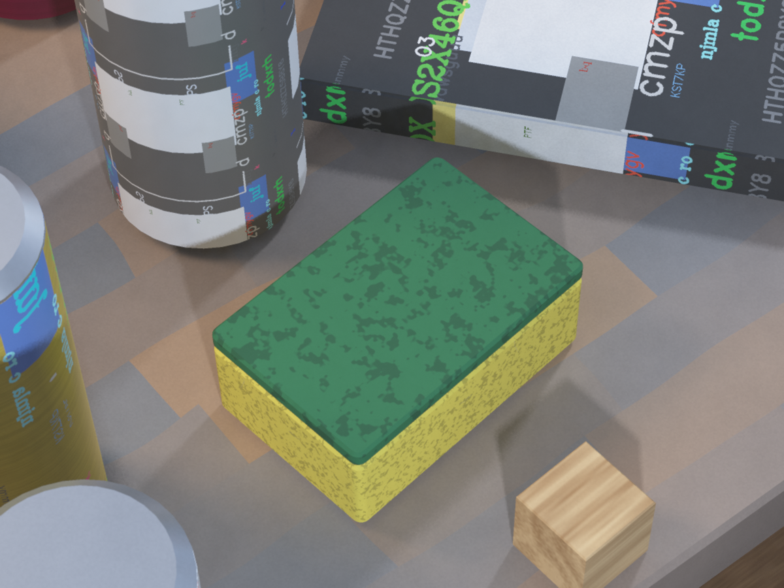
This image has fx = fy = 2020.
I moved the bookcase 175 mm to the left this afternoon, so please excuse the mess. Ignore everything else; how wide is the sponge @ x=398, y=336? about 71 mm
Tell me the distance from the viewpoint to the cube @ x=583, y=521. about 560 mm
